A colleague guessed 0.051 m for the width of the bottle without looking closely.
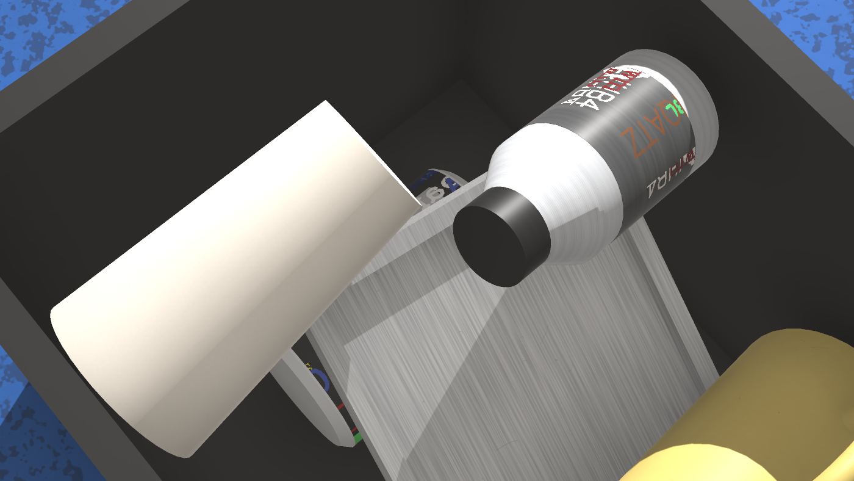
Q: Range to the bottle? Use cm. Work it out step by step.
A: Actual span: about 4.7 cm
Opposite edges: (537, 116), (629, 226)
Span in pixels = sqrt((629 - 537)^2 + (226 - 116)^2) = 143 px
Focal length: about 1490 px
Distance from the camera = focal length * actual span / span in pixels = 1490 * 4.7 / 143 = 49.0 cm
